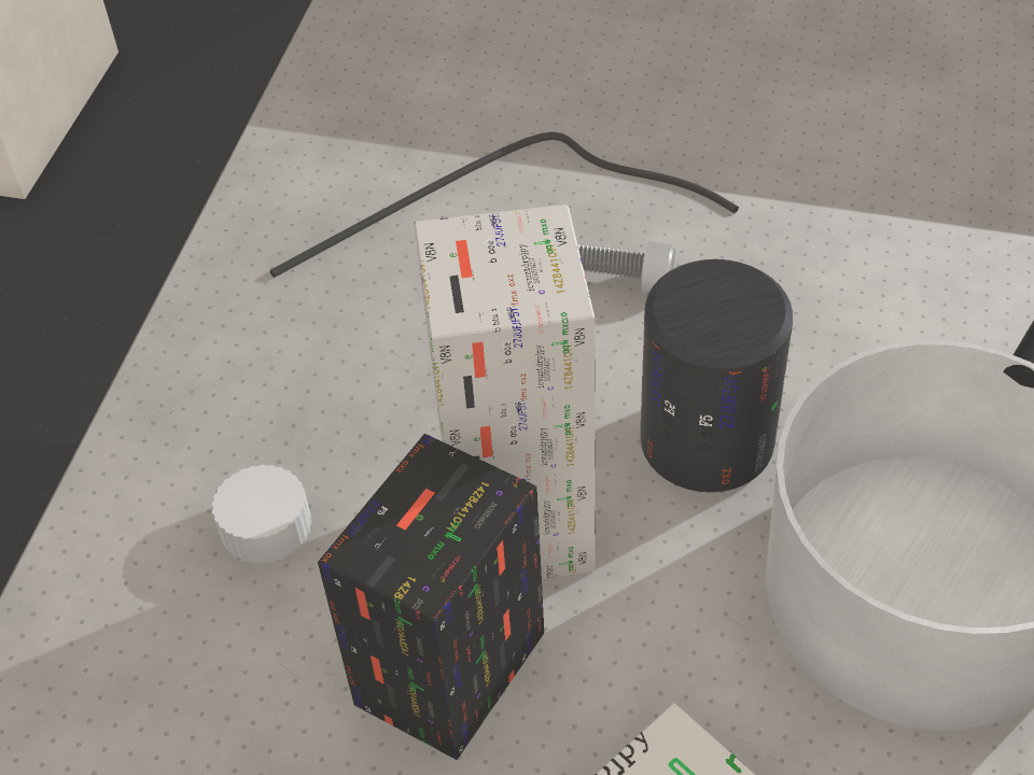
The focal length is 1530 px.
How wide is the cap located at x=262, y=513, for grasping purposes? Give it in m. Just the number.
0.045
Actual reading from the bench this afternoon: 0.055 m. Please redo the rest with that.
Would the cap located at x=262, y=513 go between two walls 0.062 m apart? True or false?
True
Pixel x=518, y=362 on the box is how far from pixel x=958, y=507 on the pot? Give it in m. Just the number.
0.344
